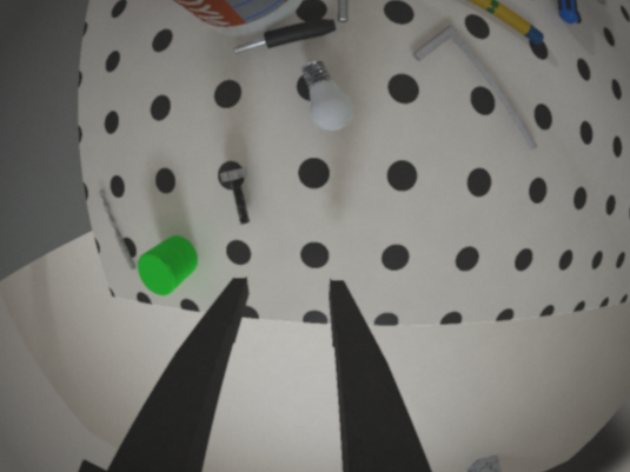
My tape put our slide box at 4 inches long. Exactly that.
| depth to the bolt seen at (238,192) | 5.3 inches. |
